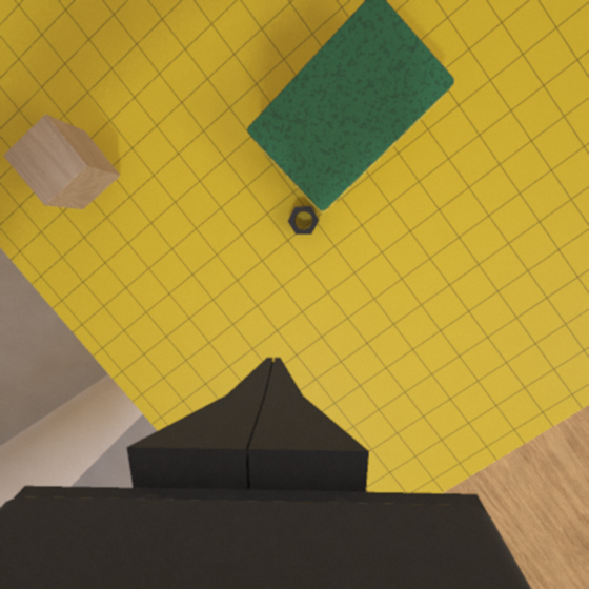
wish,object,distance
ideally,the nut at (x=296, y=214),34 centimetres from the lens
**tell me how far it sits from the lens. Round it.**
25 centimetres

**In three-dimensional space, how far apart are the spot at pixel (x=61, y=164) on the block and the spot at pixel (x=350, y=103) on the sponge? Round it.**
18 centimetres

